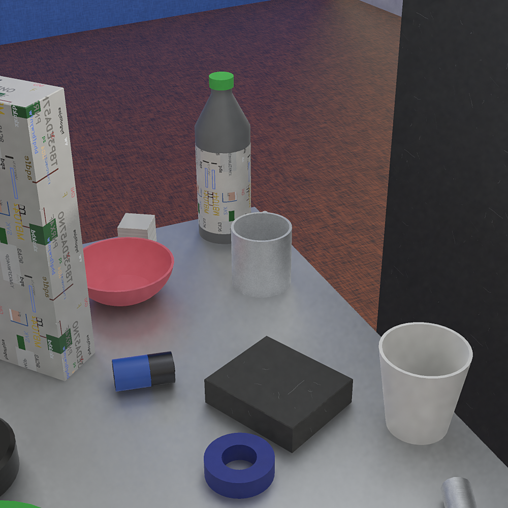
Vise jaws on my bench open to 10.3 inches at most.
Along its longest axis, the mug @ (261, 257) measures 4.1 inches.
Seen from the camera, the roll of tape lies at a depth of 31 inches.
